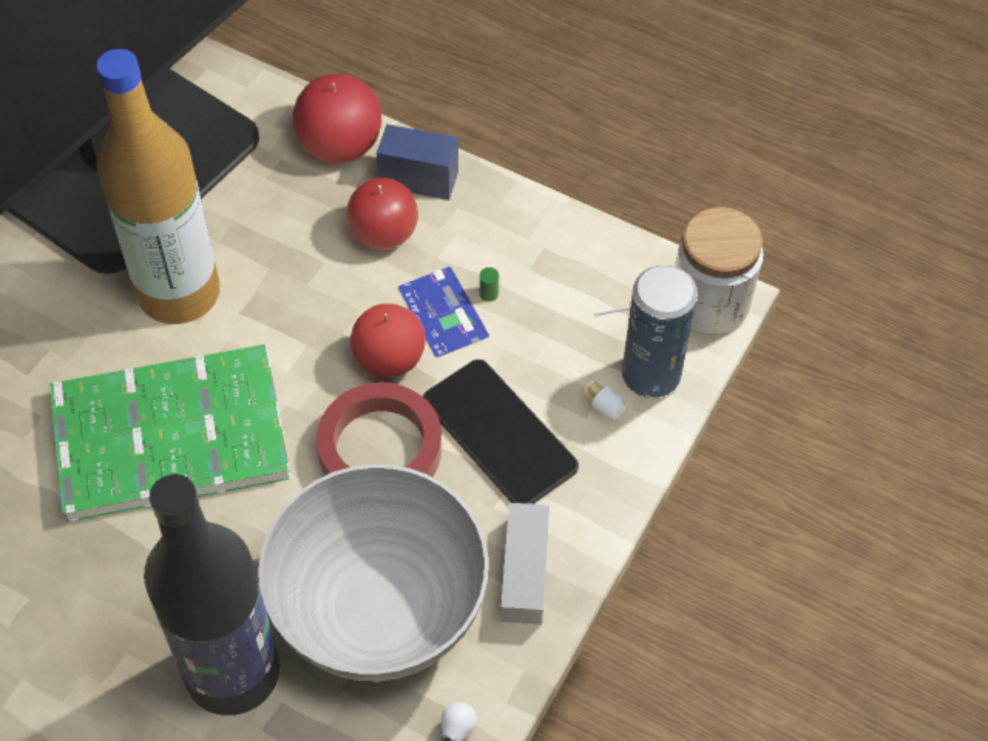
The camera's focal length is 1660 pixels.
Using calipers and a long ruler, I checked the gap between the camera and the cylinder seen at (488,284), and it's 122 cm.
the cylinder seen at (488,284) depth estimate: 122 cm
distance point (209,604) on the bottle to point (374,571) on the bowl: 20 cm
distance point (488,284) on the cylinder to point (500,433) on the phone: 12 cm
